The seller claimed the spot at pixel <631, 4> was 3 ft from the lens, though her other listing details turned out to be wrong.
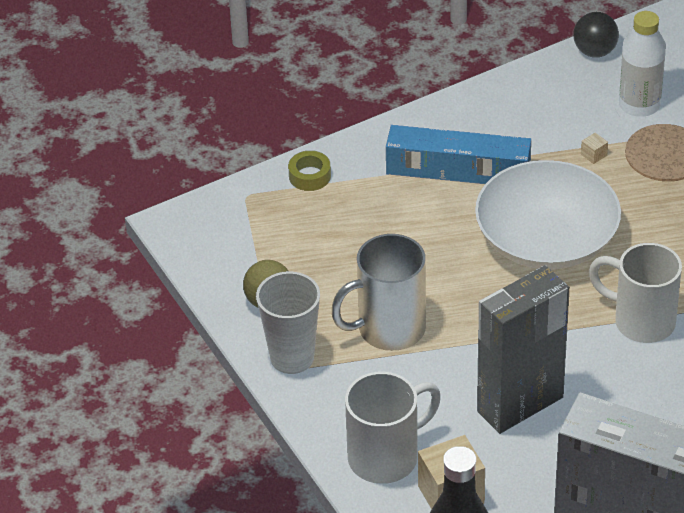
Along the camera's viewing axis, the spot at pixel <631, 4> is 14 ft out.
